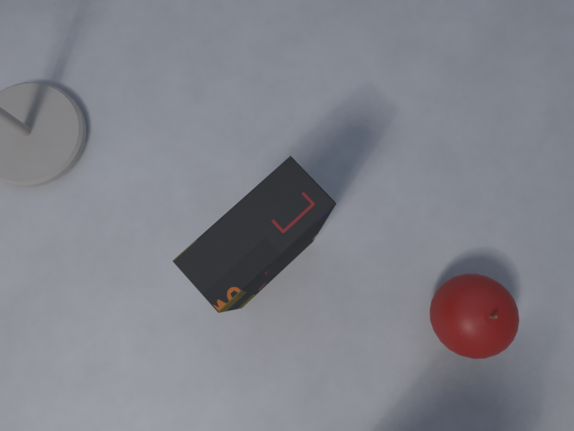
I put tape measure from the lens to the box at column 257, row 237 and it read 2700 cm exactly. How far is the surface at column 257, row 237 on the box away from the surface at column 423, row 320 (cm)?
24.2 cm

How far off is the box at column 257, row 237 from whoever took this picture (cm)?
2700 cm can't be right. It looks like about 26.8 cm.

